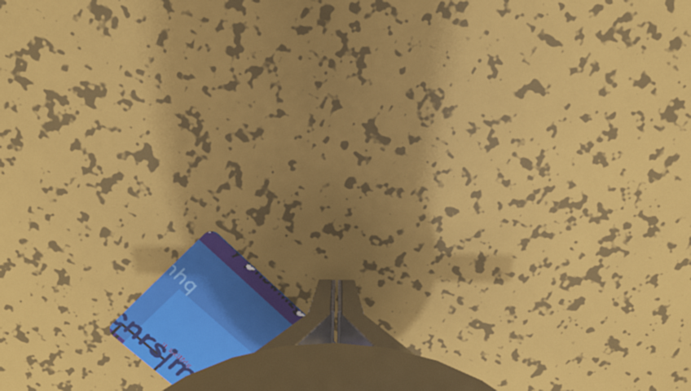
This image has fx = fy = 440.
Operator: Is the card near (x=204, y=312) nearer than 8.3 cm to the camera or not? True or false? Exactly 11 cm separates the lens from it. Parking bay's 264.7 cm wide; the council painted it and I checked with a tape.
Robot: False
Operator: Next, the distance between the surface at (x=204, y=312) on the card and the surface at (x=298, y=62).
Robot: About 6.5 cm
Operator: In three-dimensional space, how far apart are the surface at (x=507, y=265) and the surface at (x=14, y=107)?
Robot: About 12 cm
